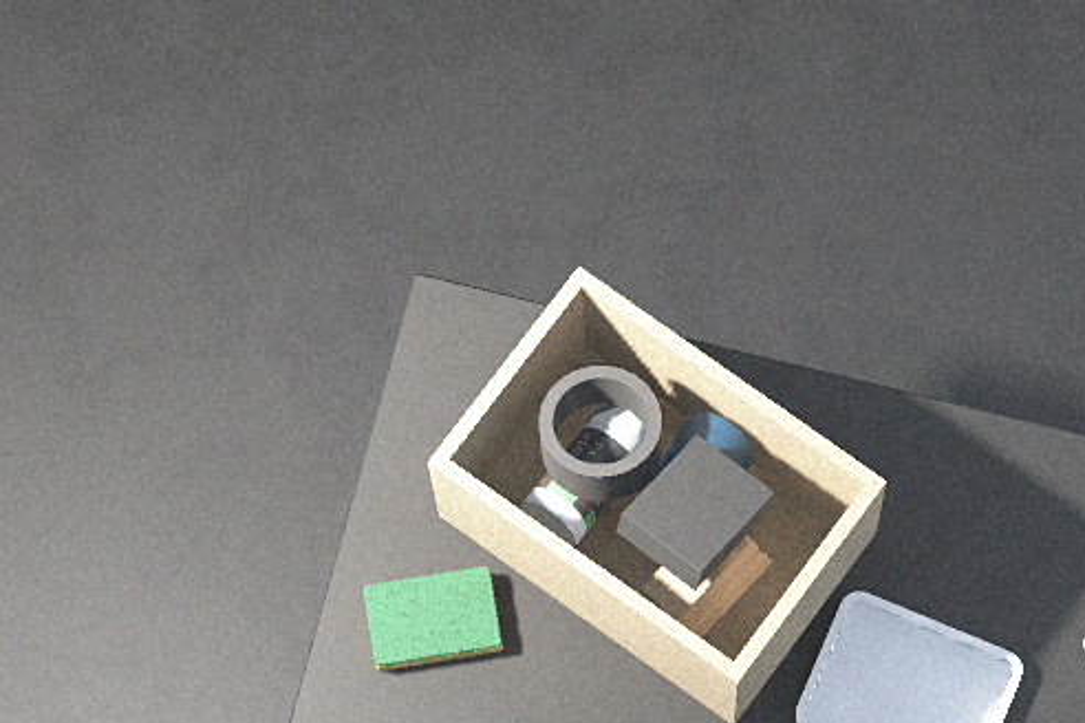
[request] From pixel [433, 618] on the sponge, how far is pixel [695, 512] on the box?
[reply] ~0.26 m
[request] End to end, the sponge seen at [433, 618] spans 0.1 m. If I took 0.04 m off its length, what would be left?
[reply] 0.06 m
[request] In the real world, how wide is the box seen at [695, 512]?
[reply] ~0.1 m
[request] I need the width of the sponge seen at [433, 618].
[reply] ~0.07 m
